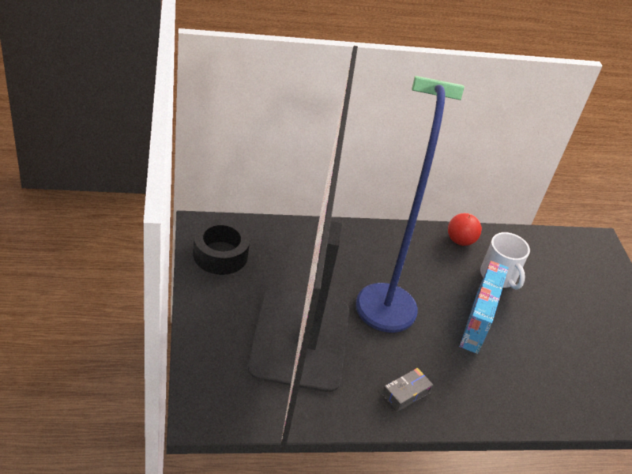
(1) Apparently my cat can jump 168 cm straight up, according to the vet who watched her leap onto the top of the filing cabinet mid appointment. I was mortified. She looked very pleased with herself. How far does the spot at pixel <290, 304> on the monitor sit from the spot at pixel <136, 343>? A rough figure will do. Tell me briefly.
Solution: Roughly 102 cm.
